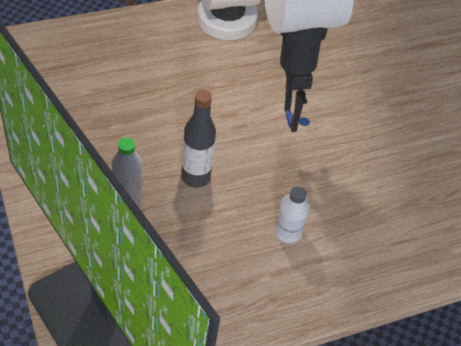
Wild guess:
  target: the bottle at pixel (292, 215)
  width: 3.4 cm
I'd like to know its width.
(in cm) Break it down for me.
Depth ≈ 144.8 cm
Edge pixels: (279, 211), (306, 217)
Span in pixels = √((306 − 279)² + (217 − 211)²) = 28 px
Focal length ≈ 790 px
Real span = depth × span in pixels ÷ focal length = 144.8 × 28 ÷ 790 = 5.1 cm
